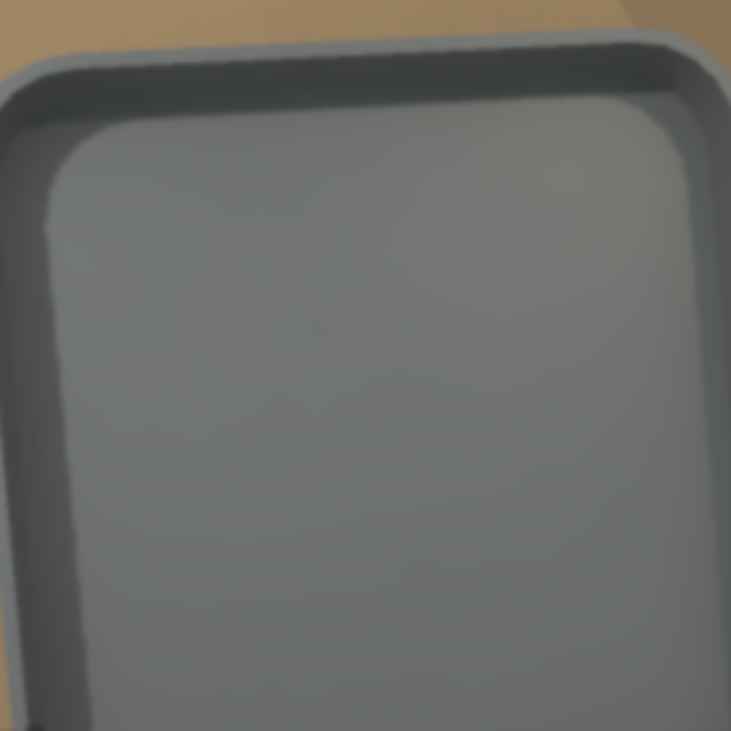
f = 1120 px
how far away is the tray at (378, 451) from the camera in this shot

18.9 centimeters.

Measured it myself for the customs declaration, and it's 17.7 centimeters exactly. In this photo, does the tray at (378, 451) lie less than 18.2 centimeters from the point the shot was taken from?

Yes.

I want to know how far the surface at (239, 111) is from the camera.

18.1 centimeters.

